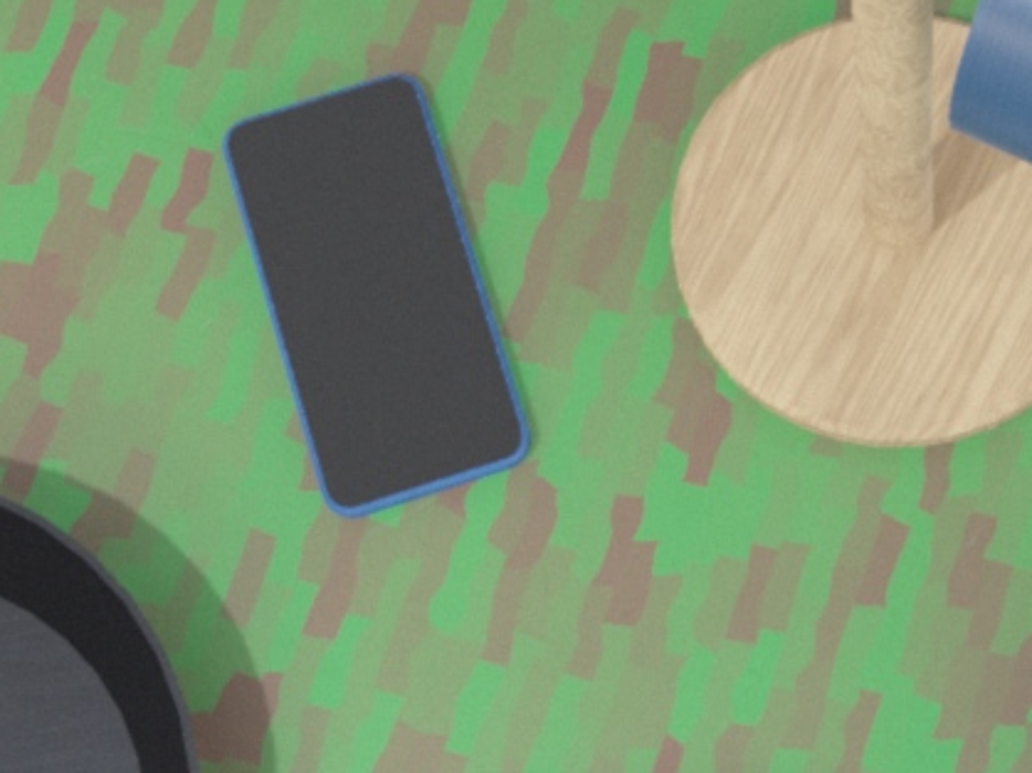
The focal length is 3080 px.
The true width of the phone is 0.072 m.
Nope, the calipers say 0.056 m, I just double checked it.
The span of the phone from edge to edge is 0.056 m.
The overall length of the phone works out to 0.117 m.
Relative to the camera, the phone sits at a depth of 0.832 m.
